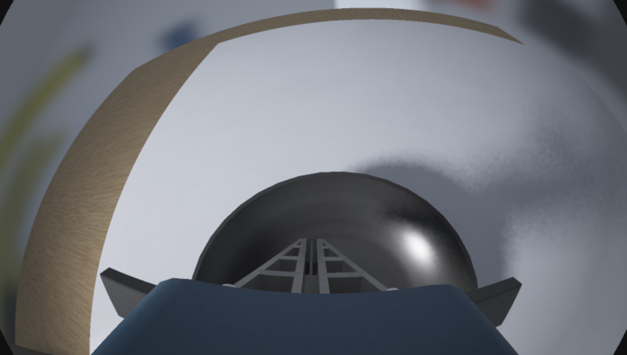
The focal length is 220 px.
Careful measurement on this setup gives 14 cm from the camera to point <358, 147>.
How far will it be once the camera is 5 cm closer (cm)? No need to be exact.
9 cm

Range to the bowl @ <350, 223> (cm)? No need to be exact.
roughly 10 cm

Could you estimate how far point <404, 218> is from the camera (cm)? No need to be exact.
roughly 9 cm

